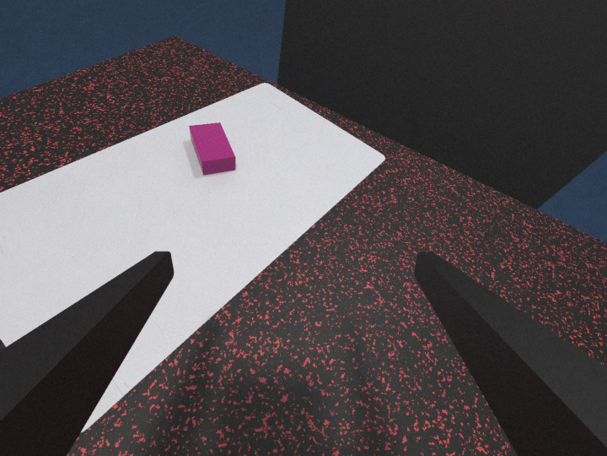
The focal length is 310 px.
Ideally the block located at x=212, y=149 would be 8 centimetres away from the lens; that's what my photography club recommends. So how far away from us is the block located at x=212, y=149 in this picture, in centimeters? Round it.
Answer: 30 centimetres
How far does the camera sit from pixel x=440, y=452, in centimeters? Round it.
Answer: 19 centimetres
